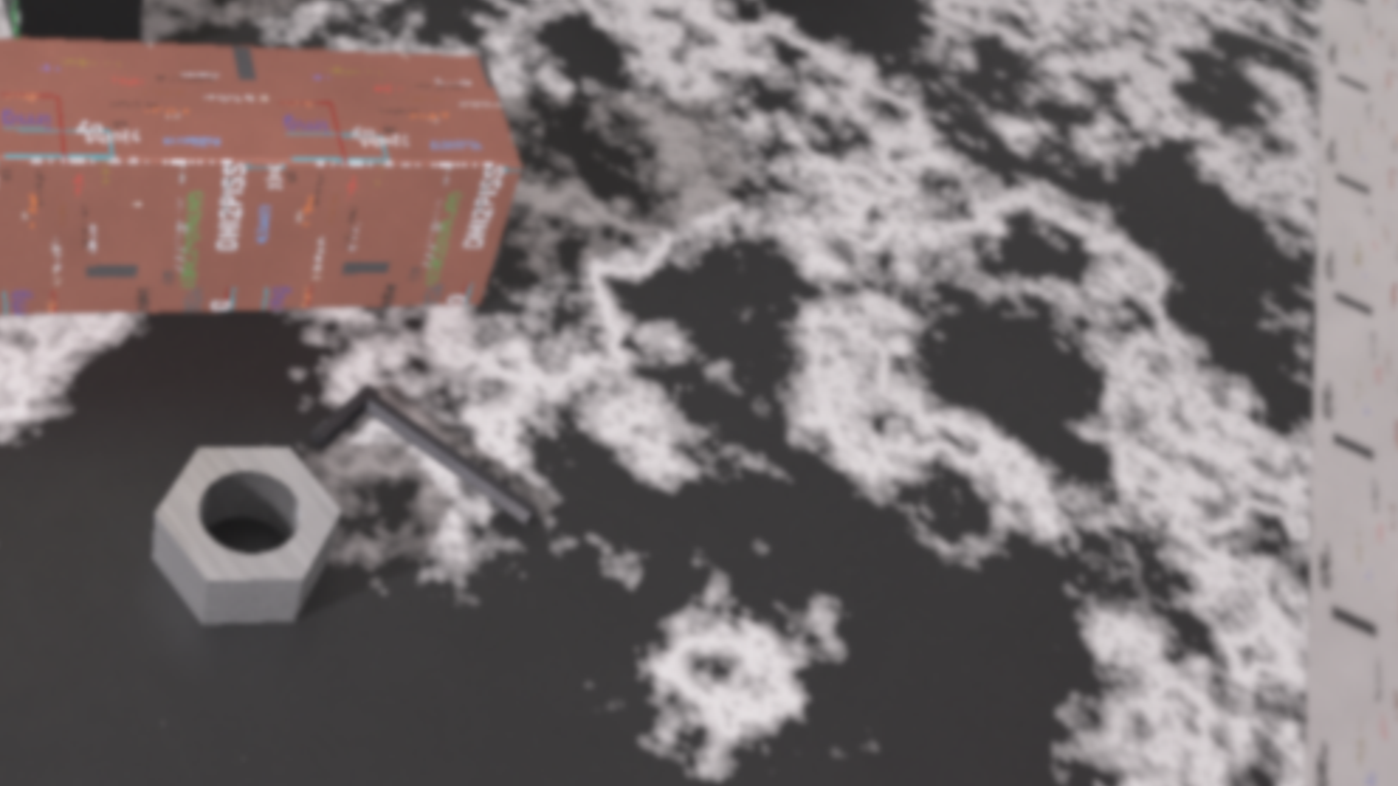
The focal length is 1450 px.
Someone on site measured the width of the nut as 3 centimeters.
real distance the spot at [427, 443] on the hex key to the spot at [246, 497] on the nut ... 3.9 centimeters
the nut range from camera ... 26.2 centimeters
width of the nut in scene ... 3 centimeters
